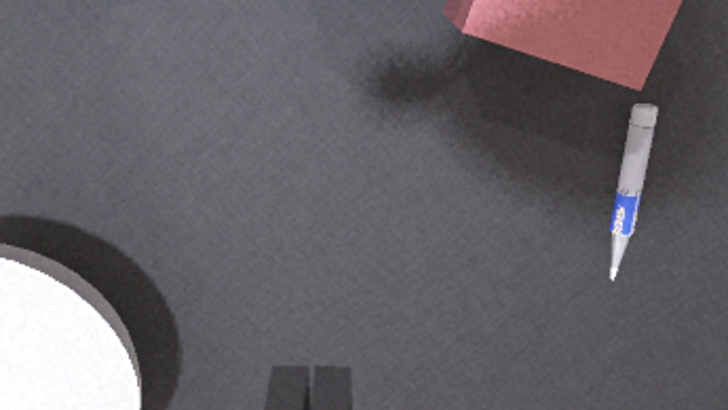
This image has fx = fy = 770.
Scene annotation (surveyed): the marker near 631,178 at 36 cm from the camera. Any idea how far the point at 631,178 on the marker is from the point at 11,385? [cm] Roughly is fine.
33 cm
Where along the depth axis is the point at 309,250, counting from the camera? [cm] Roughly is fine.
38 cm
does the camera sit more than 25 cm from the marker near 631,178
Yes
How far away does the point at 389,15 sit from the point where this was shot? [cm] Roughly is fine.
34 cm
